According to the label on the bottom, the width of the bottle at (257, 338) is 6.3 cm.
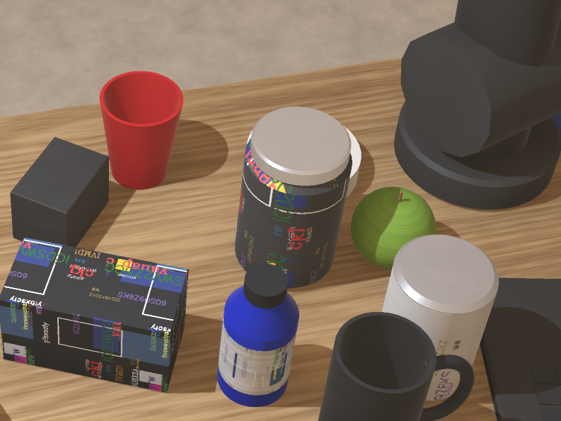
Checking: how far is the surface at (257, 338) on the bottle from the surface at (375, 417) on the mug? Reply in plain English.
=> Straight line: 11.9 cm.
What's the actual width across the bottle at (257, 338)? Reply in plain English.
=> 6.3 cm, going by the figure you gave.
